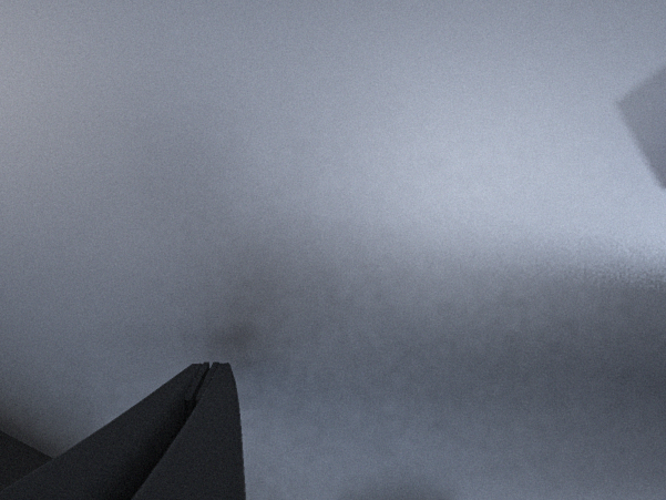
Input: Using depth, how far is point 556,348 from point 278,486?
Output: 111 mm.
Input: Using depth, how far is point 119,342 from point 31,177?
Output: 57 mm.
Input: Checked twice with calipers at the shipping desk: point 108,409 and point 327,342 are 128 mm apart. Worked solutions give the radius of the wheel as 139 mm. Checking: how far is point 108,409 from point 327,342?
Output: 128 mm.
